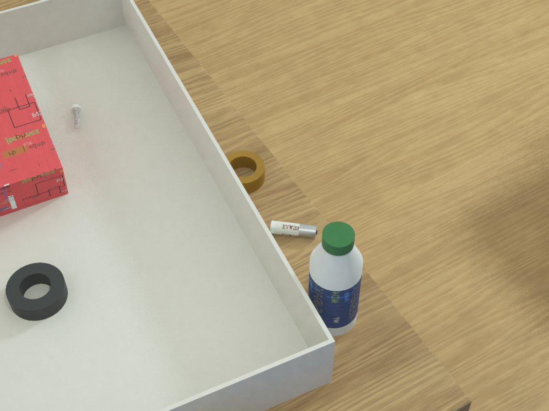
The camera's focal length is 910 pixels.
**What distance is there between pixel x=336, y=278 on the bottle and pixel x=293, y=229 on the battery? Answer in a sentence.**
It comes to 6.1in.

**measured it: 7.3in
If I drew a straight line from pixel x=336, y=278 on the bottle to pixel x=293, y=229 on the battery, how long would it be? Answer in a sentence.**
You said it's 7.3in.

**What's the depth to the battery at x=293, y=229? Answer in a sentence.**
It's 46.2in away.

